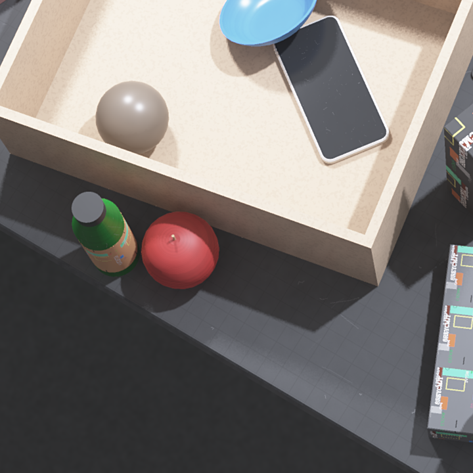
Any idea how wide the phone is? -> 0.2 feet
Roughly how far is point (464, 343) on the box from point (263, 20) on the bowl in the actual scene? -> 1.3 feet
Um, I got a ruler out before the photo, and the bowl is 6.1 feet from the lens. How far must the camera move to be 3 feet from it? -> 3.1 feet
